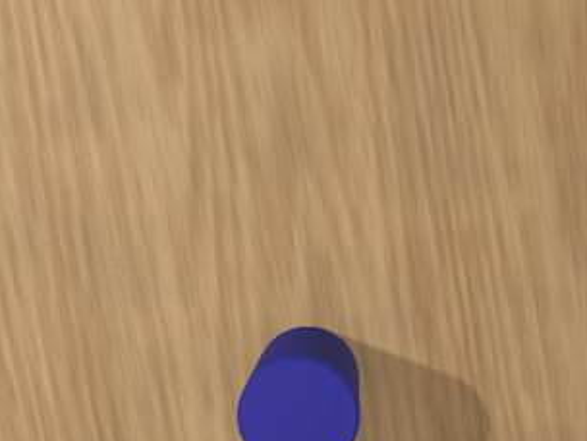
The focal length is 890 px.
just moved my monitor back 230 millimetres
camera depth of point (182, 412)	443 millimetres
